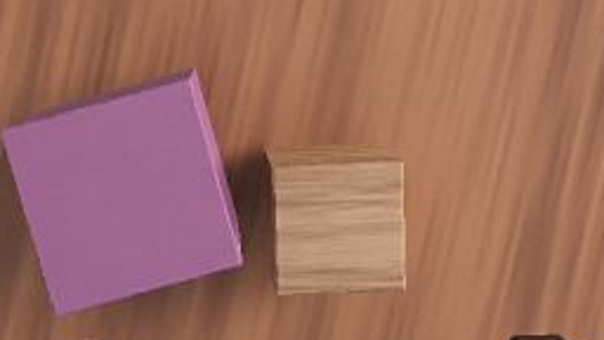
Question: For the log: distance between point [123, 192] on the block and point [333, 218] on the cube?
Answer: approx. 1.9 inches

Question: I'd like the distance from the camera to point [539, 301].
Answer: approx. 8.8 inches

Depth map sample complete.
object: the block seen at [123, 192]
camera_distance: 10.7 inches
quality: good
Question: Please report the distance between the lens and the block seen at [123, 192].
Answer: 10.7 inches

